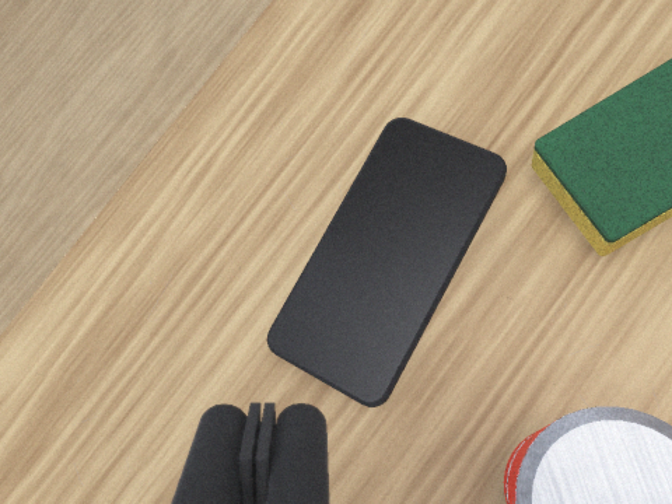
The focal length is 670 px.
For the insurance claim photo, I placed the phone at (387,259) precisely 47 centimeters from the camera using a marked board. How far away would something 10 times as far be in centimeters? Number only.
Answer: 470
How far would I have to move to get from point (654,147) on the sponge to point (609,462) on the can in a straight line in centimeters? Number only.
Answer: 24.7
